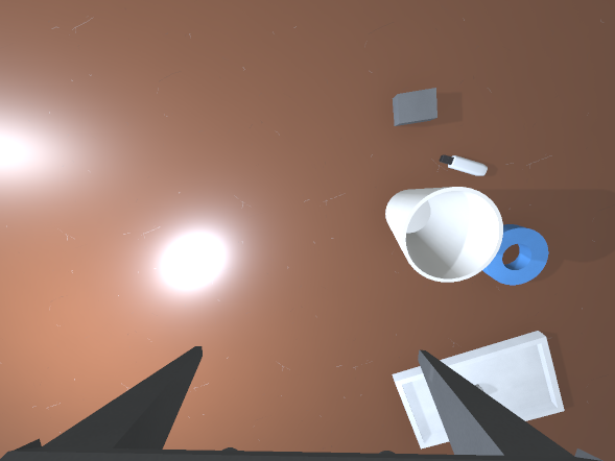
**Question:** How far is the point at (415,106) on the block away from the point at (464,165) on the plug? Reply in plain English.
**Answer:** Looks like 8.4 cm.

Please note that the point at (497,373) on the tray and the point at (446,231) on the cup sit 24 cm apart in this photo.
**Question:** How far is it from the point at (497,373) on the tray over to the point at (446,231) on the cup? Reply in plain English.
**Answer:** 24 cm

